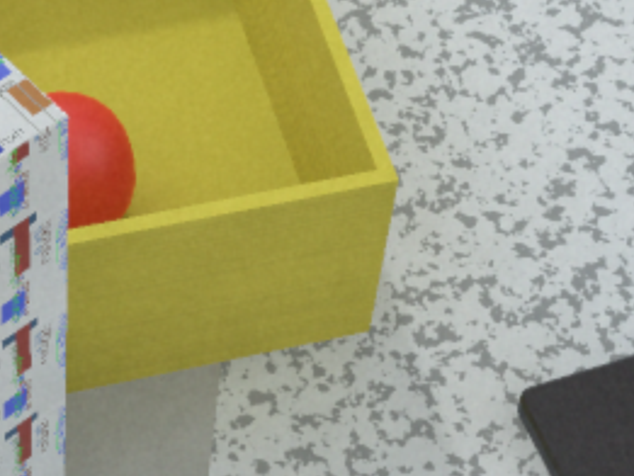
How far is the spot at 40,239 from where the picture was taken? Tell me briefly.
About 87.8 centimeters from the camera.
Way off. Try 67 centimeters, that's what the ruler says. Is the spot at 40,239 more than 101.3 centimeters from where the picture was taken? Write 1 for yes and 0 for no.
0
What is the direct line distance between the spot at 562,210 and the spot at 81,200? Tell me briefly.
19 centimeters
